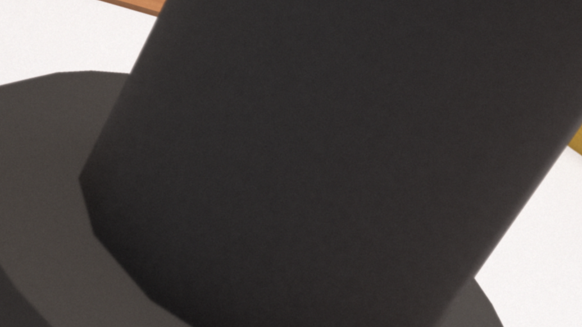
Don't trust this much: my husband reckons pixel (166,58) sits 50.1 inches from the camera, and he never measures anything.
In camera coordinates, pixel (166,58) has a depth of 5.6 inches.
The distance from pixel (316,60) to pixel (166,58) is 1 inch.
